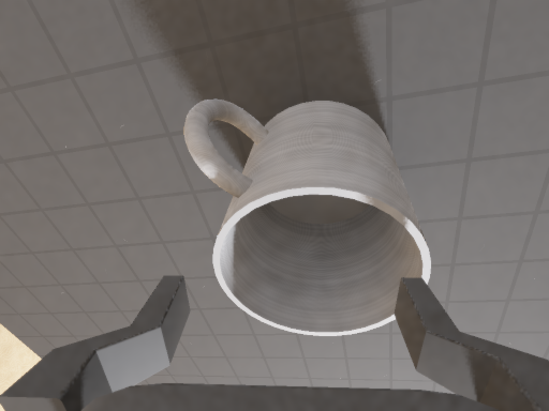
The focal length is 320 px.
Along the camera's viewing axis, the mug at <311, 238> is 21.8 cm out.
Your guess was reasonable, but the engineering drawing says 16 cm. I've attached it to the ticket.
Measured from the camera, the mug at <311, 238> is 16 cm away.
